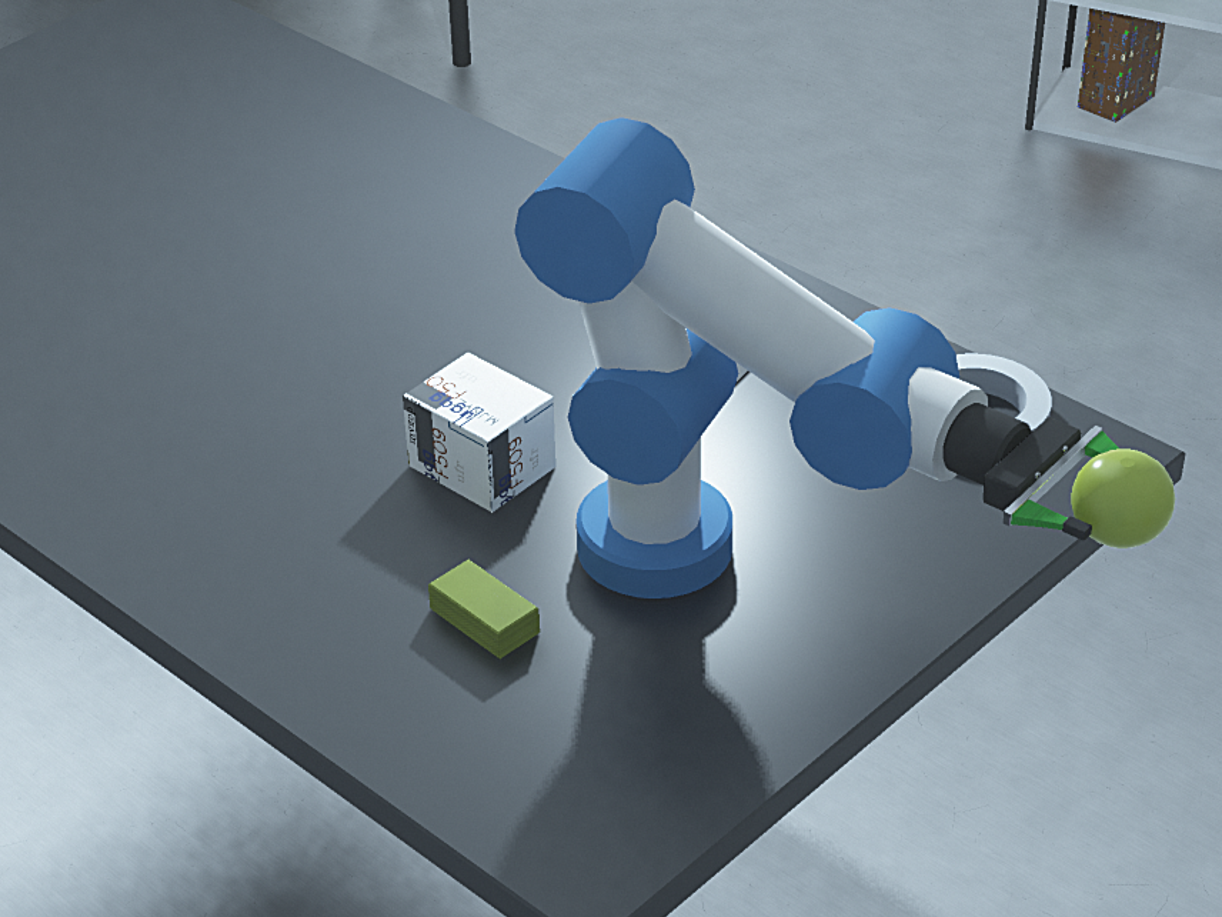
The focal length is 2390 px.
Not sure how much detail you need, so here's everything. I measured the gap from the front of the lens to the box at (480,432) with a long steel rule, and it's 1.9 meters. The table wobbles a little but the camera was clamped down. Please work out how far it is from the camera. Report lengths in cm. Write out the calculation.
Depth = 190.0 cm (from the question)
No estimate is needed, so the answer is 190.0 cm.
